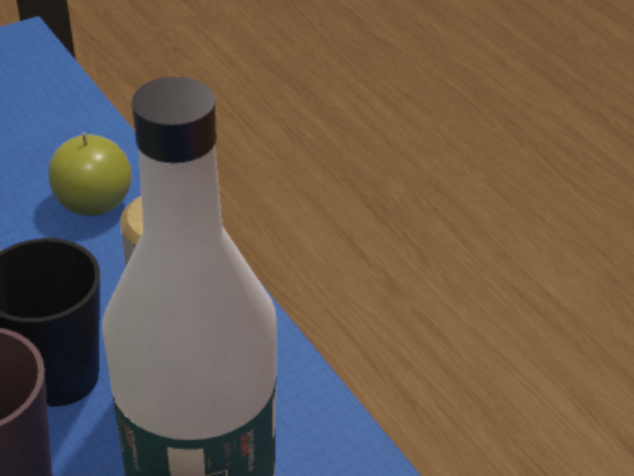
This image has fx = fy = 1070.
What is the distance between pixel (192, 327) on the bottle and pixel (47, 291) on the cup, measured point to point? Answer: 10 inches
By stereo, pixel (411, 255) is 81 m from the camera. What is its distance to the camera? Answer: Roughly 81 inches. The 81 m figure must have the wrong number or unit.
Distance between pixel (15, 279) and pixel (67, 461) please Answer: 5 inches
